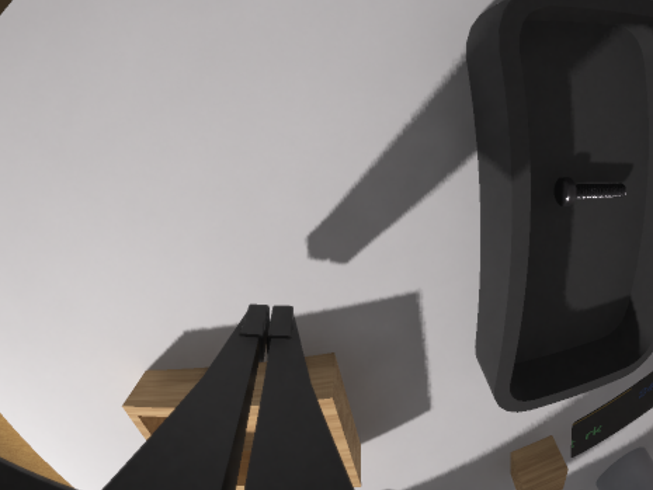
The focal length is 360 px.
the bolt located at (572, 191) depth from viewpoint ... 117 millimeters
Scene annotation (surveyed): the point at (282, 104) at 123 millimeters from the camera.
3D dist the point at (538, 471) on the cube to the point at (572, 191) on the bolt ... 176 millimeters
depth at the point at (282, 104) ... 123 millimeters
